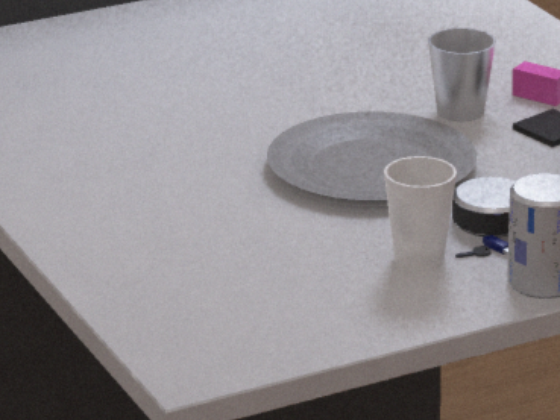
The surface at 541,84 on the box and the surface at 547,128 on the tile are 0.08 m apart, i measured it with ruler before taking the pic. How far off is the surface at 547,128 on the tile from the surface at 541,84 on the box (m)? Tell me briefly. 0.08 m
